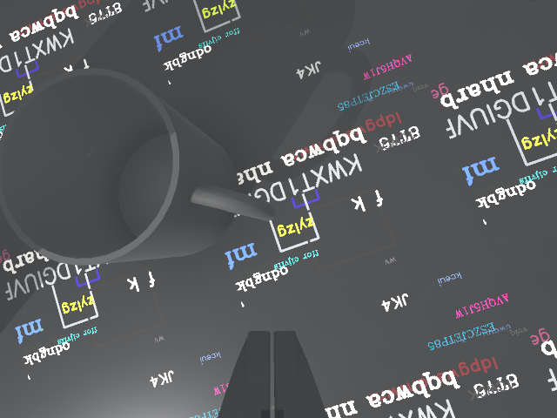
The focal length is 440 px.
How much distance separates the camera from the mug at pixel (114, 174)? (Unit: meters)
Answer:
0.3
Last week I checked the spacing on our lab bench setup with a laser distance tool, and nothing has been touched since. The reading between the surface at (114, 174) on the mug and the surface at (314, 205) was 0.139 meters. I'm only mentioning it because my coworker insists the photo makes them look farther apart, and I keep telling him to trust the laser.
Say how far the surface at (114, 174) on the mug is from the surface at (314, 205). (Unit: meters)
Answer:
0.139
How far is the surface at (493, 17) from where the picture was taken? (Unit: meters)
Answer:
0.284
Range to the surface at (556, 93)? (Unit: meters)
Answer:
0.275
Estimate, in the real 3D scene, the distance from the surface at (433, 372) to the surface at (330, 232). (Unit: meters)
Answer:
0.108
